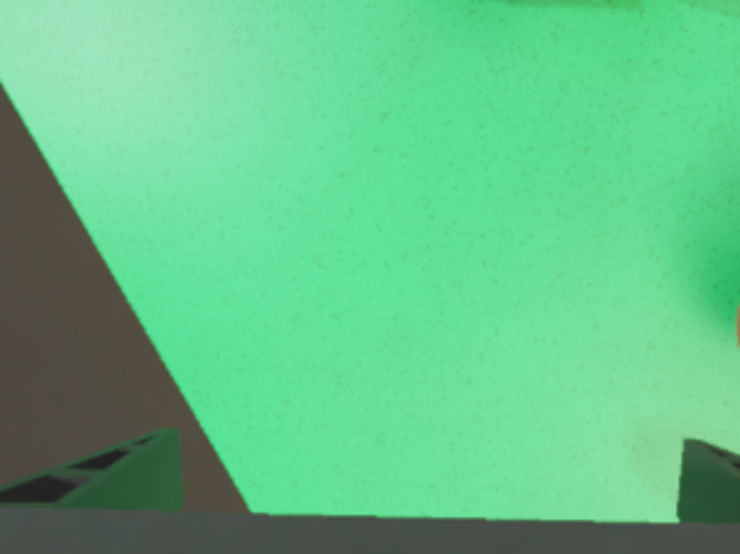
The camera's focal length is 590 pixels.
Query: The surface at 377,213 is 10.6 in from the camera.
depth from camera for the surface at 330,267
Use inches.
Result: 11
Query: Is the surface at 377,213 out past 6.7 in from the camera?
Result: Yep
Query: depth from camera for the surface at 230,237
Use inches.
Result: 11.2
